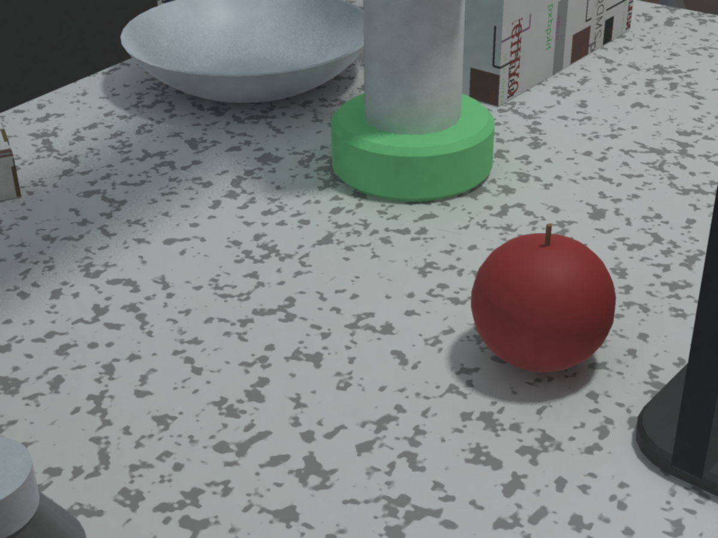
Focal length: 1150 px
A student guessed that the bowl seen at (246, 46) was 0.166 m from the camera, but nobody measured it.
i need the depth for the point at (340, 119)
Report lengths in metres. 0.688 m
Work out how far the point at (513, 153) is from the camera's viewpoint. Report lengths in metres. 0.724 m
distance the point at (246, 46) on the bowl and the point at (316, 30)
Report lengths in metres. 0.055 m
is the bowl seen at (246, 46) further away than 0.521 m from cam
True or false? True
